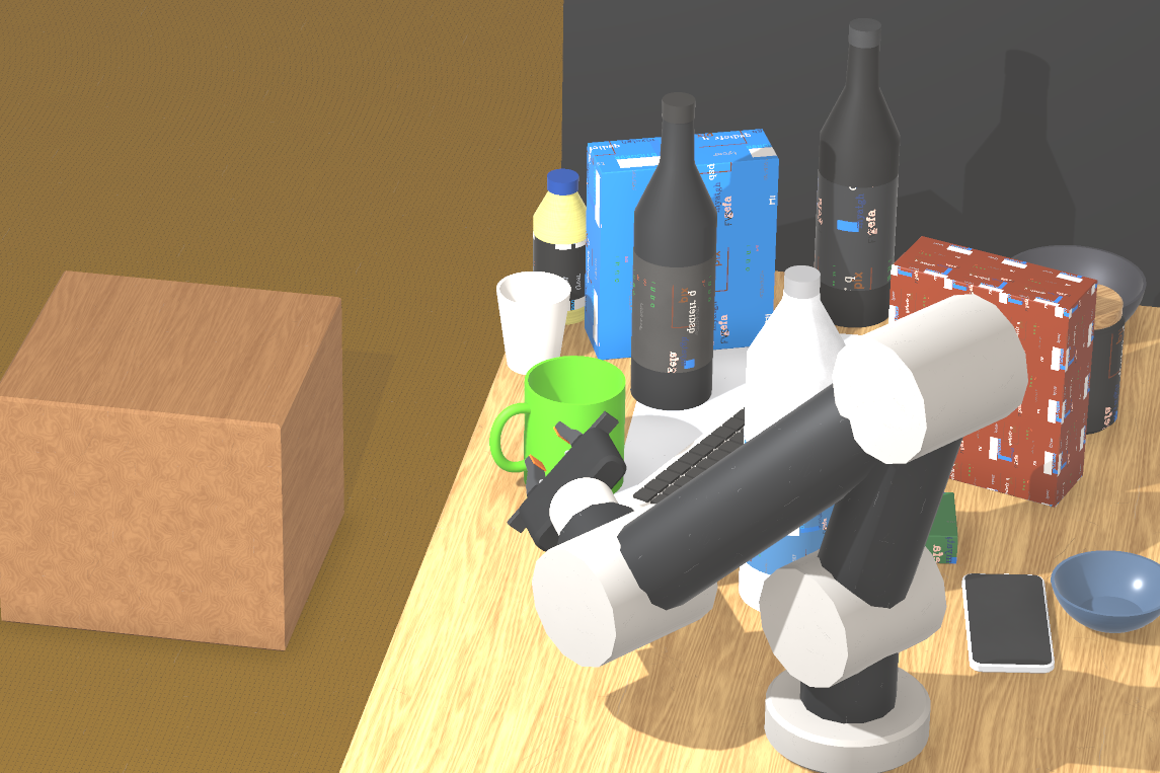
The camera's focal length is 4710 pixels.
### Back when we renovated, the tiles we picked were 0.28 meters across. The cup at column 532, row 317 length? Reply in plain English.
About 0.09 meters, I think.

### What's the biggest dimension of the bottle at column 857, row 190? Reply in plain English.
It's about 0.31 meters long.

